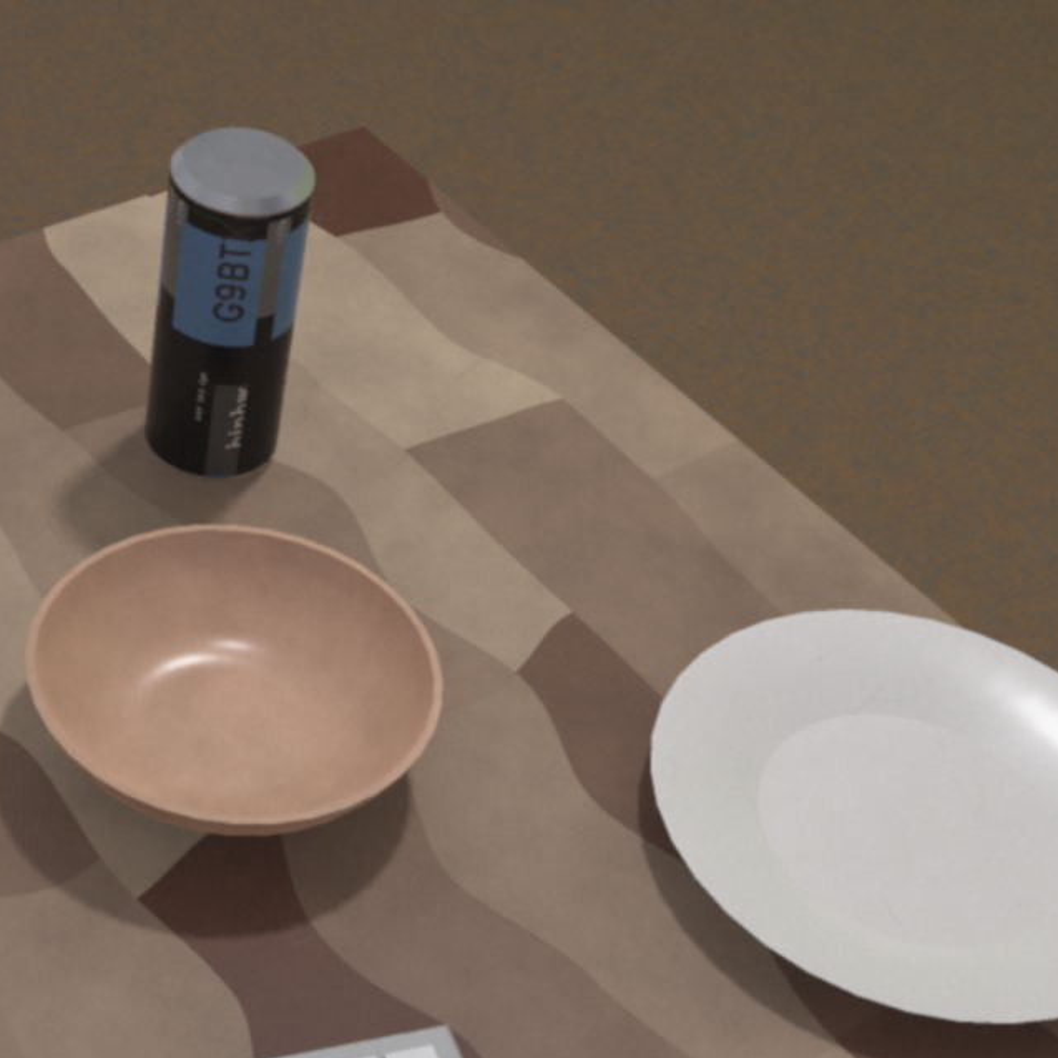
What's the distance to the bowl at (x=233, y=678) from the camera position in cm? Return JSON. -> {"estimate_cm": 91.4}
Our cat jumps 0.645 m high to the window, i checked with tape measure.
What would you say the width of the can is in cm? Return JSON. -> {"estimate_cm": 5.1}
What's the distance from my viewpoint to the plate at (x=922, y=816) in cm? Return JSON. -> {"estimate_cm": 90}
